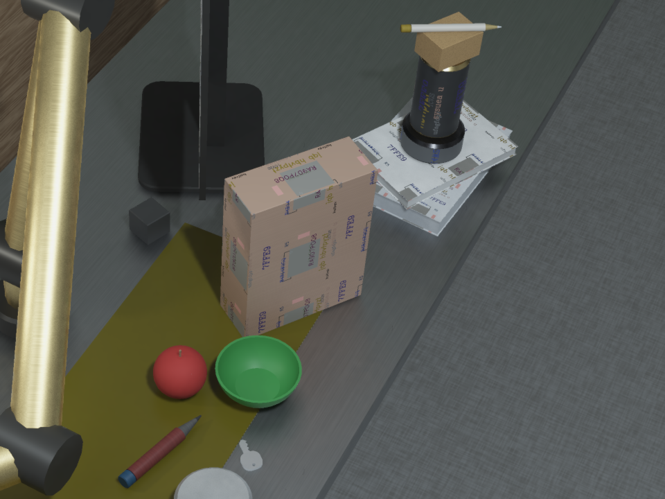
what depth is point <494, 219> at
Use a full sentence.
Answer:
Seen from the camera, point <494, 219> lies at a depth of 9.8 feet.
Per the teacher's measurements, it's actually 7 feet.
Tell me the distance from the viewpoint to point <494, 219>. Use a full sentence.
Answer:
Point <494, 219> sits 7 feet from the camera.
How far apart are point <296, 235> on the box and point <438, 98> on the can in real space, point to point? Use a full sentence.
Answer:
Measured point to point, point <296, 235> on the box and point <438, 98> on the can are 0.8 feet apart.
